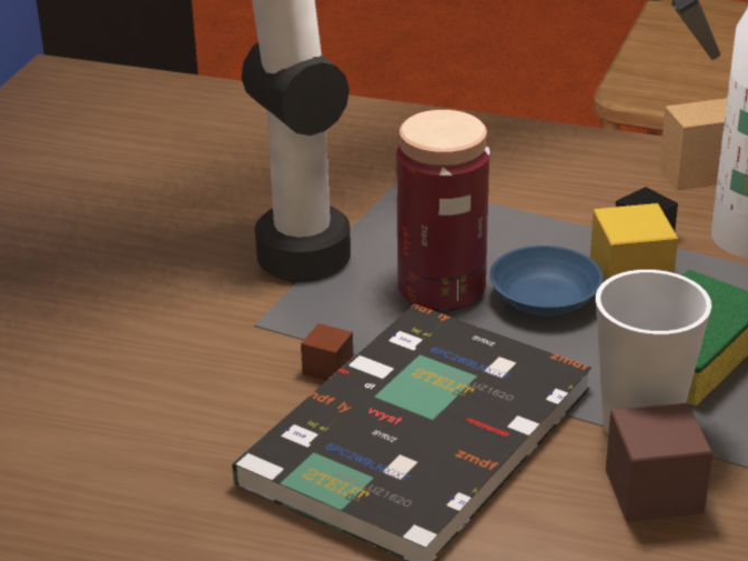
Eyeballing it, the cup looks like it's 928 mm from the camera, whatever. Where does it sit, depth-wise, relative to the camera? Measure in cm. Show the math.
True size ≈ 6.7 cm
Edge pixels: (599, 352), (699, 347)
Size in pixels = √((699 − 599)² + (352 − 347)²) = 100 px
Focal length ≈ 1570 px
Depth = focal length × true size / size in pixels = 1570 × 6.7 / 100 = 105.2 cm
